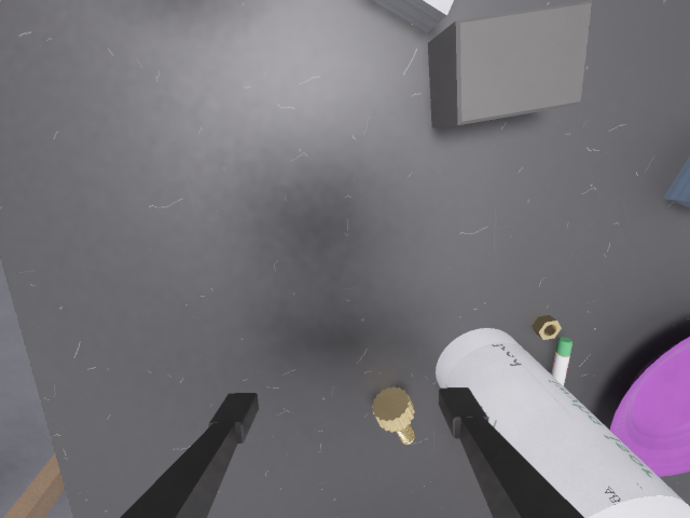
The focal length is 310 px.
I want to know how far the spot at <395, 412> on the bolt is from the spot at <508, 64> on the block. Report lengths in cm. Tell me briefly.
Just about 18 centimetres.
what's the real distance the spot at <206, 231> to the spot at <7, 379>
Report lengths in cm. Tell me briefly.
Around 161 centimetres.
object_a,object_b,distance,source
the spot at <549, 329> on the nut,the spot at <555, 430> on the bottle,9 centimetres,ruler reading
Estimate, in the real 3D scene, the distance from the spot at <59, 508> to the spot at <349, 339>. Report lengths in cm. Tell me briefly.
219 centimetres
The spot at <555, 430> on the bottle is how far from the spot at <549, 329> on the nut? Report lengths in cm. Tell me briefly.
Based on your figure, 9 centimetres.
